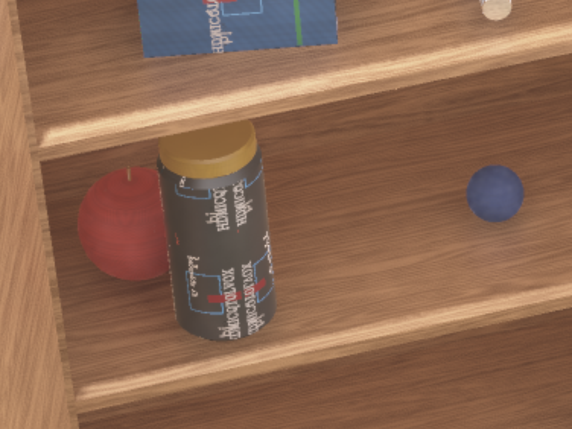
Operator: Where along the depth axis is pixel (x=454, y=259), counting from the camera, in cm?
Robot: 240
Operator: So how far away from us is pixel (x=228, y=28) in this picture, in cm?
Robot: 224
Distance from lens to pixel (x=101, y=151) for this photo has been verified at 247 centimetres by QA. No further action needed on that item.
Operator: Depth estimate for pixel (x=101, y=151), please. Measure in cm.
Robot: 247
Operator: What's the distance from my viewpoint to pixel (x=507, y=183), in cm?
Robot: 240
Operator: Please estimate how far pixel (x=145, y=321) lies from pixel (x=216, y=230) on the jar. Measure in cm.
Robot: 12
